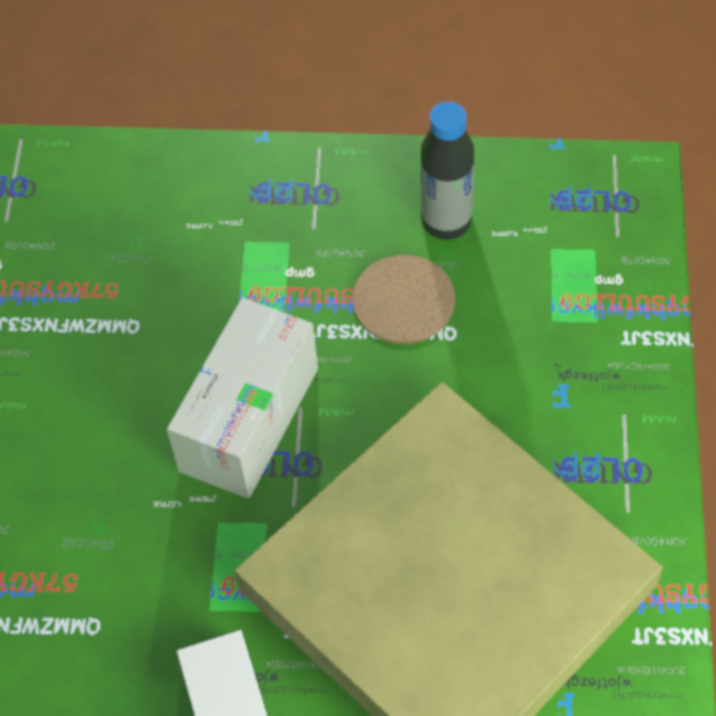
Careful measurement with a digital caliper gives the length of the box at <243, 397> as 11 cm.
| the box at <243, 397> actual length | 11 cm |
